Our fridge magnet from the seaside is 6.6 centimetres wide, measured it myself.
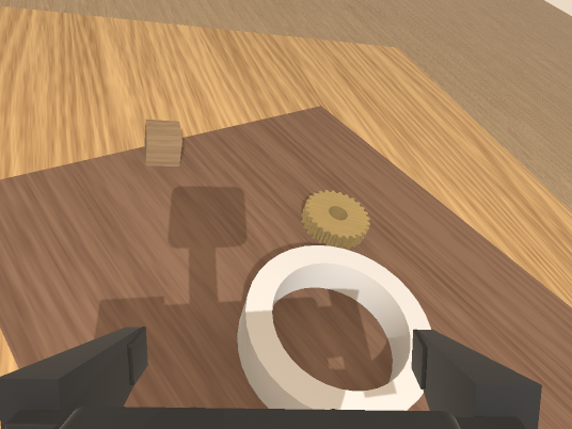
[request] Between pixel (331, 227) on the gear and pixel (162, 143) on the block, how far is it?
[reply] The distance is about 13 centimetres.
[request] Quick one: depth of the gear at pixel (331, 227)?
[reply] The camera is 30.1 centimetres from the gear at pixel (331, 227).
